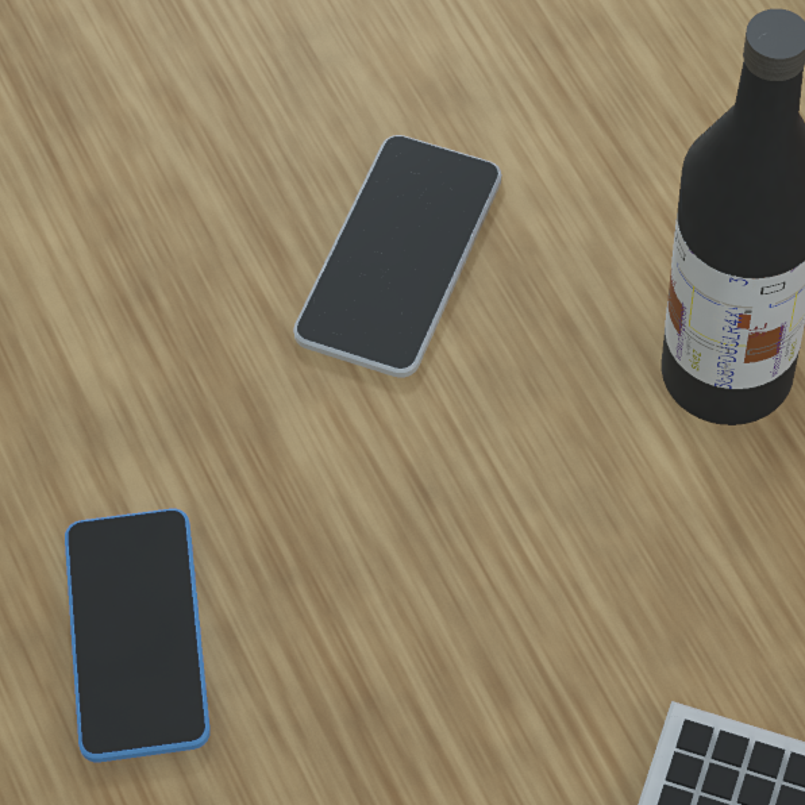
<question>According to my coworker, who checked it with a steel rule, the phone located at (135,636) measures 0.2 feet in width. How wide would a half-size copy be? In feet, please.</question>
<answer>0.1 feet</answer>
